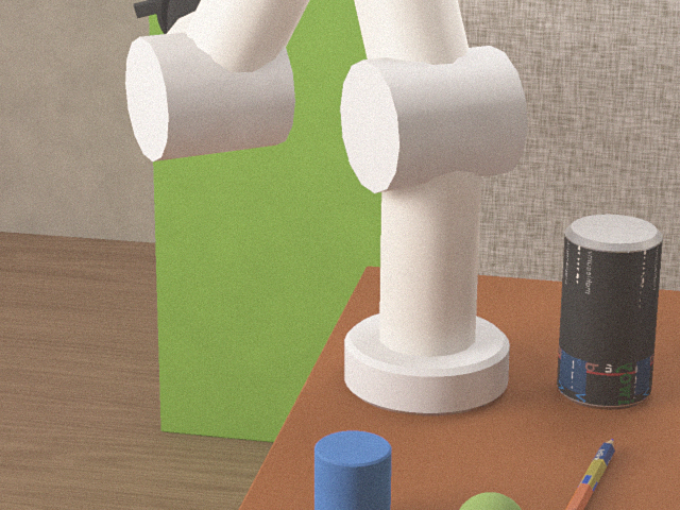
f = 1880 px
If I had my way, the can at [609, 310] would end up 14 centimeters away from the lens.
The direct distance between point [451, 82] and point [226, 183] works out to 157 centimeters.
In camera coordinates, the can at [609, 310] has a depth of 126 centimeters.
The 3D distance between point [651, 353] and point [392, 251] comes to 19 centimeters.
